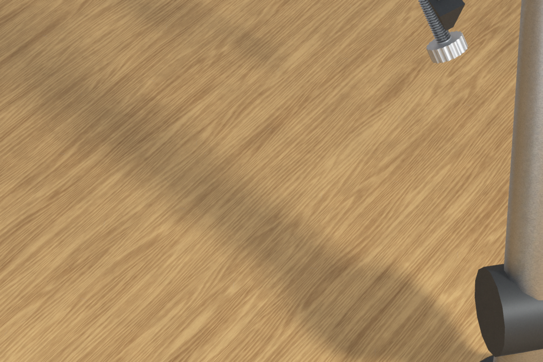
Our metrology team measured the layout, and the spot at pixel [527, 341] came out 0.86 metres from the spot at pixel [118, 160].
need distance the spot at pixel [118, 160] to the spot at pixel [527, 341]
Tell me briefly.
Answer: I'll go with the given 0.86 metres.
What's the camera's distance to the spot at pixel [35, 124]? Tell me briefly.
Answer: The depth is 2.58 metres.
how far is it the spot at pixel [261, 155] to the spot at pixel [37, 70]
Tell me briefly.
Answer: Straight line: 0.46 metres.
